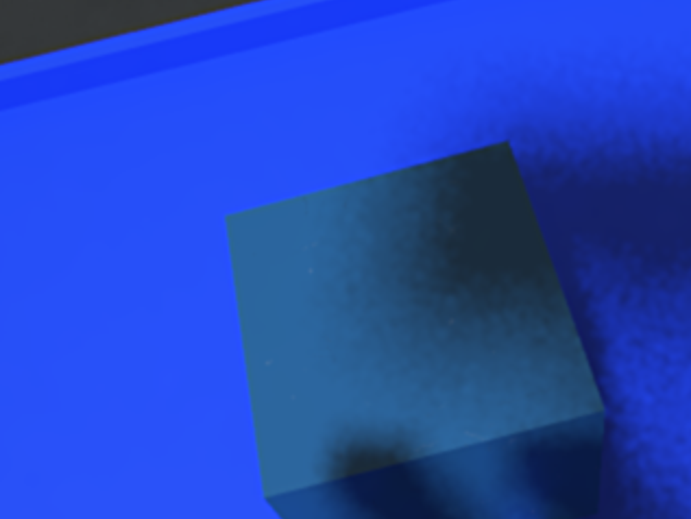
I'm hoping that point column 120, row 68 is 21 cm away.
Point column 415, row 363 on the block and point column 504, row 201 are 3 cm apart.
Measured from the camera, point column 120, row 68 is 24 cm away.
